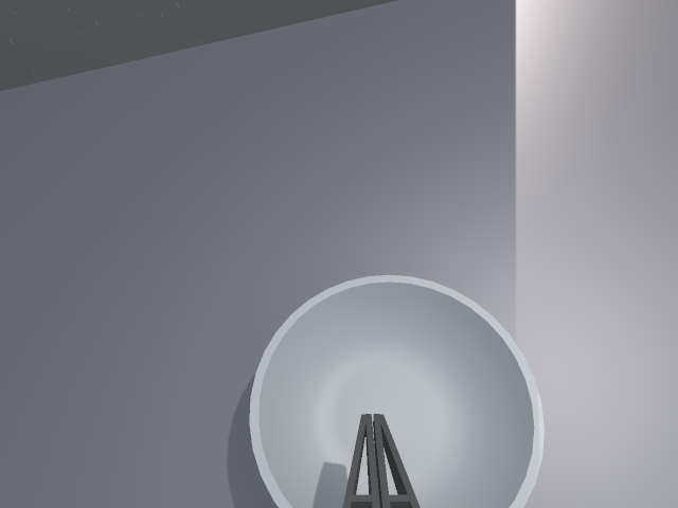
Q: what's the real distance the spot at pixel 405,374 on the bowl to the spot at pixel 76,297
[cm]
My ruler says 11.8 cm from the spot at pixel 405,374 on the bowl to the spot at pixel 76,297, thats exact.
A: 11.8 cm
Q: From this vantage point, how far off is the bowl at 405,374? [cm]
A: 14.5 cm
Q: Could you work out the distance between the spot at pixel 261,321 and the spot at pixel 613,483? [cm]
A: 11.4 cm
